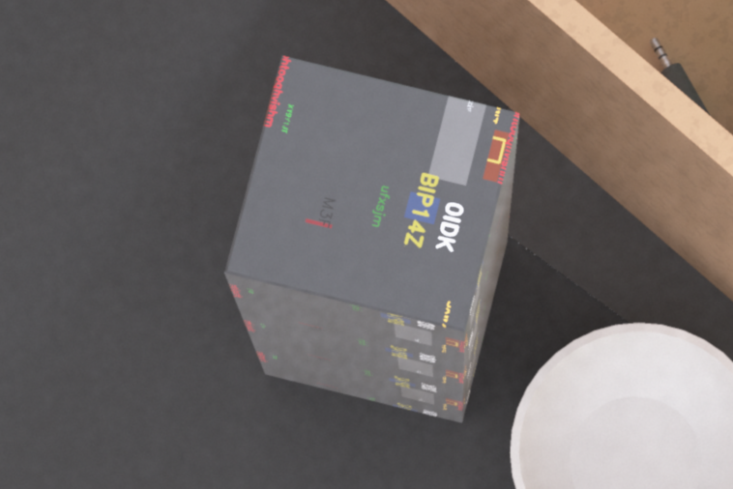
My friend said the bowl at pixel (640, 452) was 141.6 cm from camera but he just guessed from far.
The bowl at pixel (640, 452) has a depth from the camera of 118.4 cm.
